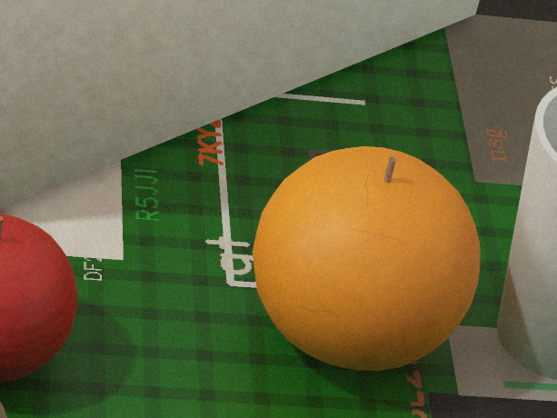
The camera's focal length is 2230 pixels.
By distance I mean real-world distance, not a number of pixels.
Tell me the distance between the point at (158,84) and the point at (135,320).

0.101 m

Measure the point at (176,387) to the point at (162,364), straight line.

0.012 m

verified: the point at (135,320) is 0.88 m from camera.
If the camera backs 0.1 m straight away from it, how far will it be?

0.98 m

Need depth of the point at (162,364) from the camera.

0.864 m

